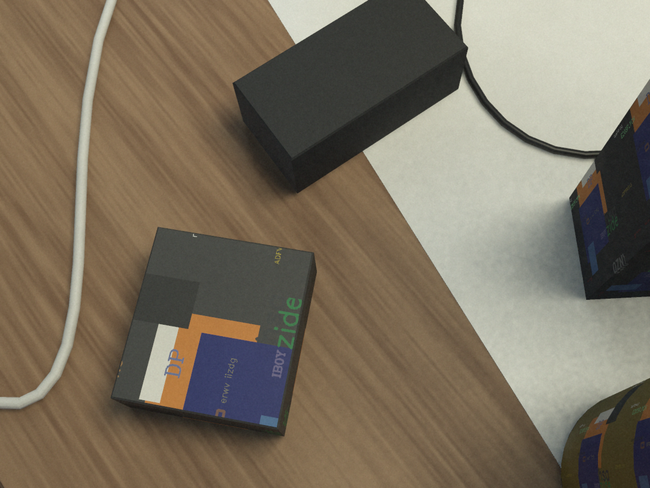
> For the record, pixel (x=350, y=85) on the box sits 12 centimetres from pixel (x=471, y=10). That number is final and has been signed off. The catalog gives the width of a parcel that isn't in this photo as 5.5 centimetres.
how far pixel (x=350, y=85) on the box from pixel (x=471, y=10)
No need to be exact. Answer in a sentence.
It's 12 centimetres.
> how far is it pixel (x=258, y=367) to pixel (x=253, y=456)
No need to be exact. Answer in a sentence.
It comes to 5 centimetres.
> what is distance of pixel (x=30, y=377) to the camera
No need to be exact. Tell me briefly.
Depth: 41 centimetres.
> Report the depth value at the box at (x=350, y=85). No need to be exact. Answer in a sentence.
That's 41 centimetres.
